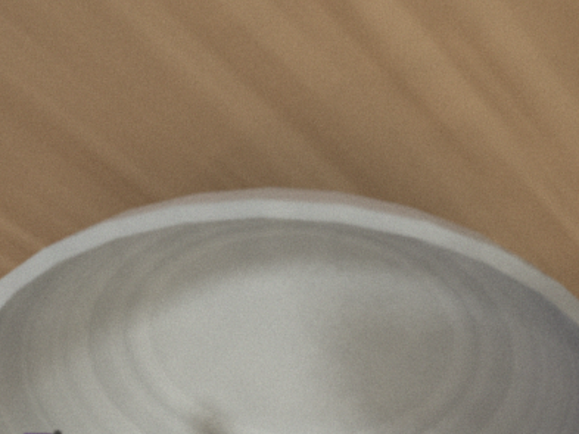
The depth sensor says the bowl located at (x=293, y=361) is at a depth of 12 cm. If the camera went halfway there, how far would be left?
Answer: 6 cm
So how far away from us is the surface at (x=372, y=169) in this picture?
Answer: about 9.5 cm
